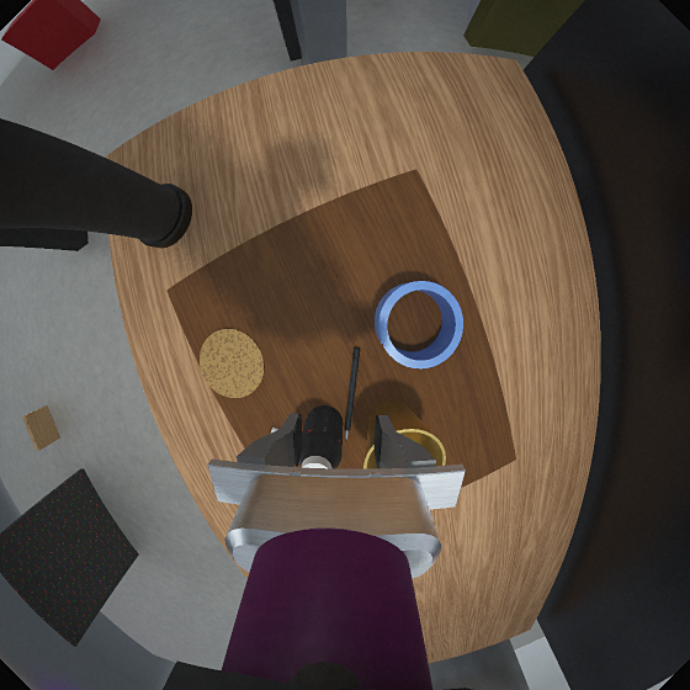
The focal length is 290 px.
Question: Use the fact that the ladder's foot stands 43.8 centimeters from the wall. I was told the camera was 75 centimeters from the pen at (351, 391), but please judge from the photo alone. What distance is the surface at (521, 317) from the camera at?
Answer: 34.6 centimeters

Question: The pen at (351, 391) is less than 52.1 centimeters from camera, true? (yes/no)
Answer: Yes

